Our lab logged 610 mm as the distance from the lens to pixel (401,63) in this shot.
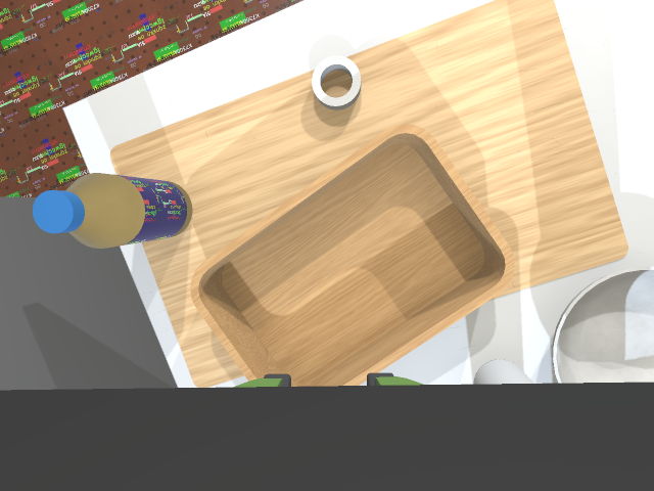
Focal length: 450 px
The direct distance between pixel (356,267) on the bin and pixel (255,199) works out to 172 mm.
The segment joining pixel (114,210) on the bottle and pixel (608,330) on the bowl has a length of 639 mm.
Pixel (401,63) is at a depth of 610 mm.
